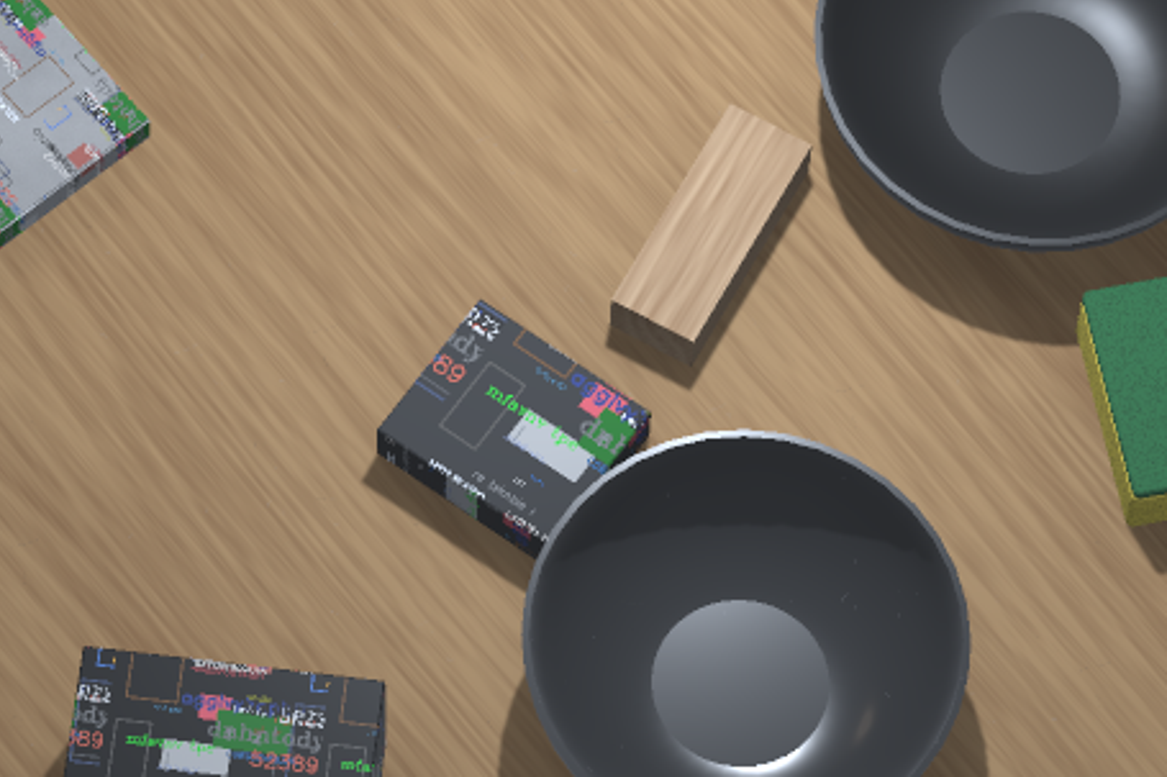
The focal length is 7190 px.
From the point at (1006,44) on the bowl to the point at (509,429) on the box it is 0.29 m.
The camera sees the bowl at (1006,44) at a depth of 3.16 m.
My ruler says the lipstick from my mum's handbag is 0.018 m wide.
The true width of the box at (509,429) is 0.09 m.
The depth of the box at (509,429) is 3.06 m.
